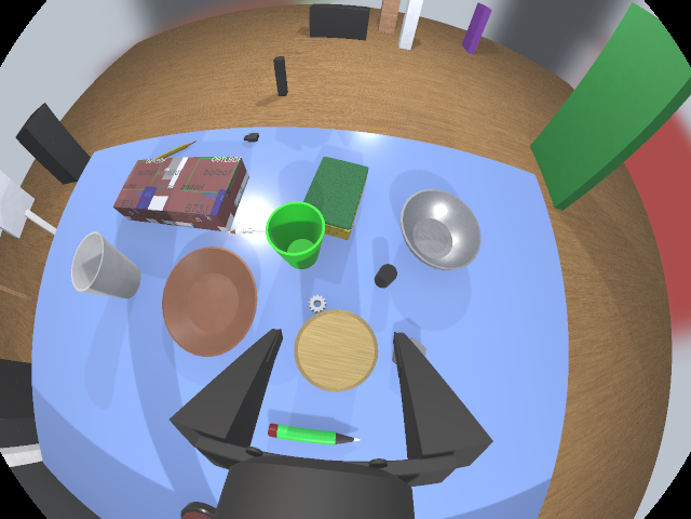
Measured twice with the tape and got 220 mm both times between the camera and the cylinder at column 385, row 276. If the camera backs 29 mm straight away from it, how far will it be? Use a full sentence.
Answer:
That would be 249 mm.
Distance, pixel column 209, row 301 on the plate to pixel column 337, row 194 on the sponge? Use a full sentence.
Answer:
Taking depth into account, pixel column 209, row 301 on the plate and pixel column 337, row 194 on the sponge are 170 mm apart.
